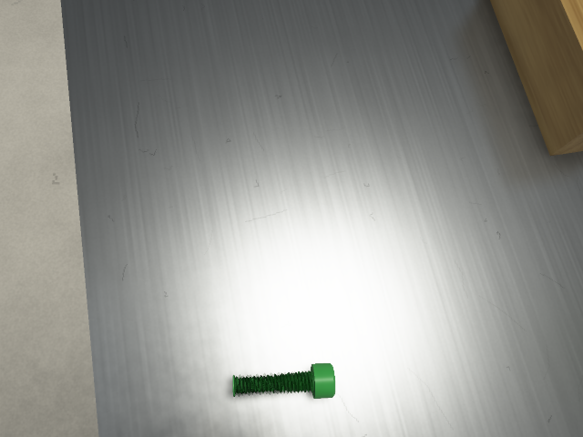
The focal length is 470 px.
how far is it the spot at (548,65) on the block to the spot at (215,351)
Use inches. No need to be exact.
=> Approximately 6 in.
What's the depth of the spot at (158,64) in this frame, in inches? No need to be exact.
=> 6 in, roughly.
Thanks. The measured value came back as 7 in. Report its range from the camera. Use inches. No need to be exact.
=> I'll go with the given 7 in.
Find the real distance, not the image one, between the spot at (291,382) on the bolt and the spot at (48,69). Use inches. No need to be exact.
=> It comes to 6 in.
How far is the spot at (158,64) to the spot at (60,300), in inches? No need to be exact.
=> I get 4 in.
